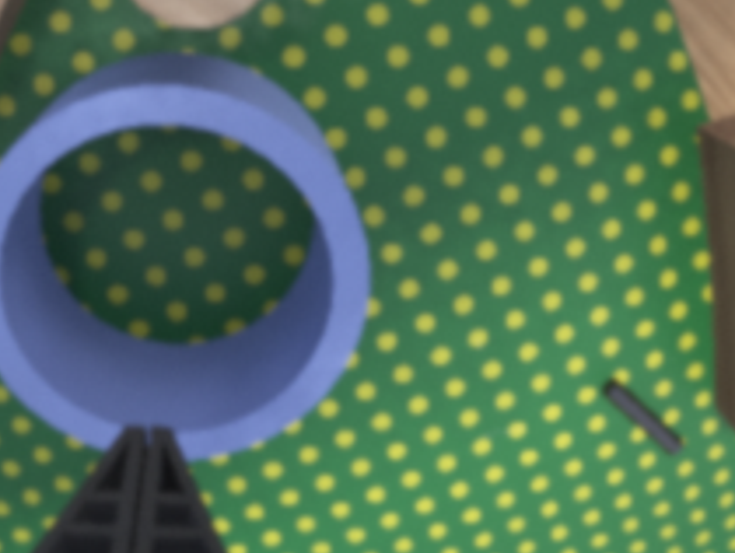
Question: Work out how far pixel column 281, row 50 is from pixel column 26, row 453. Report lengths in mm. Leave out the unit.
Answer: 146

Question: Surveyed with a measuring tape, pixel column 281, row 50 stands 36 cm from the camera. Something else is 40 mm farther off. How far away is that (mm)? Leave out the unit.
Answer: 400

